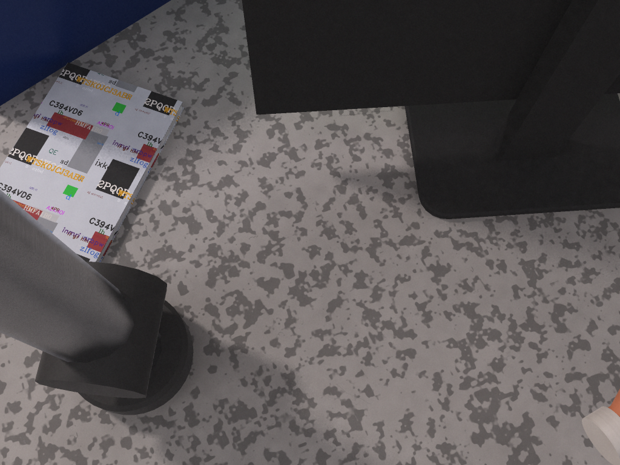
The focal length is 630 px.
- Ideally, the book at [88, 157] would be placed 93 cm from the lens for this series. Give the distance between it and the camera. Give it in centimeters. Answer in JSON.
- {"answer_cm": 60.8}
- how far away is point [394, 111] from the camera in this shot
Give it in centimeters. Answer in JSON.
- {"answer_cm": 64.4}
